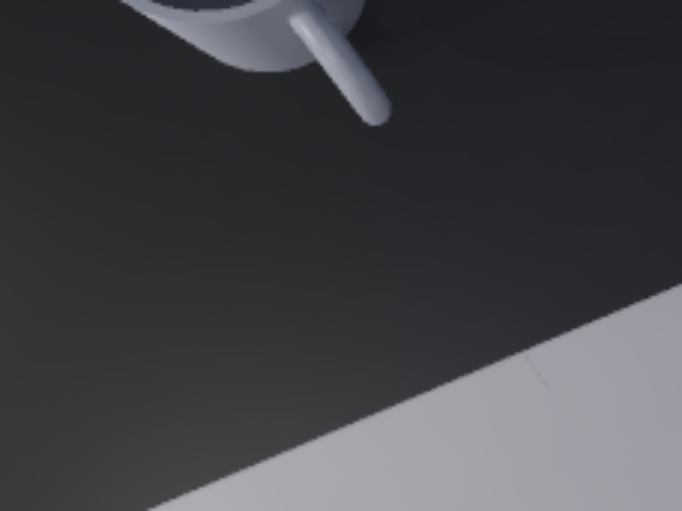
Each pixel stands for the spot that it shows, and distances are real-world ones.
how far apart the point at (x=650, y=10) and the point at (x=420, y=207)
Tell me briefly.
About 11.4 cm, straight-line.

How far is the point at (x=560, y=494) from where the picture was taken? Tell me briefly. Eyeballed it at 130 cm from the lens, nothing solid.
Close to 32.6 cm.

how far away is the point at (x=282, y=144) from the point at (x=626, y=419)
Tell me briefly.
It comes to 16.6 cm.

